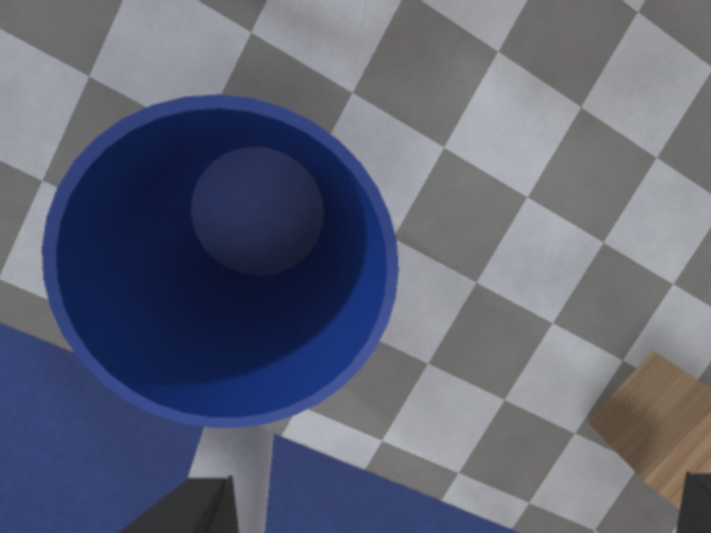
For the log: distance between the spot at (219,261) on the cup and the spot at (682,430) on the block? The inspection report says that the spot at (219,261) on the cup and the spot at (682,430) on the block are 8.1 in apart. 8.1 in
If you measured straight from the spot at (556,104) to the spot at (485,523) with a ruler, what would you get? 39.5 in
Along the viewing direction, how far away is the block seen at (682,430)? 8.9 in
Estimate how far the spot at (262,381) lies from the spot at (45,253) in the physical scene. 2.5 in
